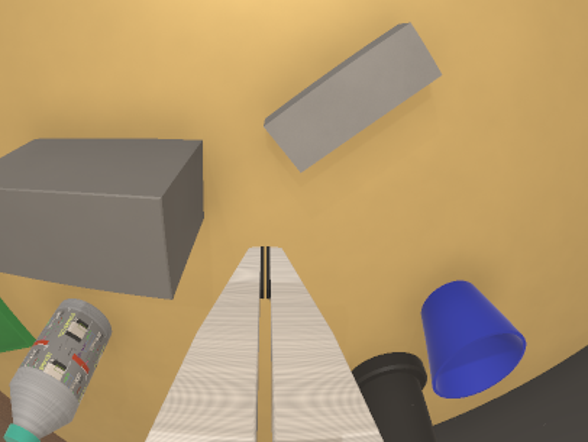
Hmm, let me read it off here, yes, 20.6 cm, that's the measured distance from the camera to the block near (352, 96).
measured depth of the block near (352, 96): 20.6 cm
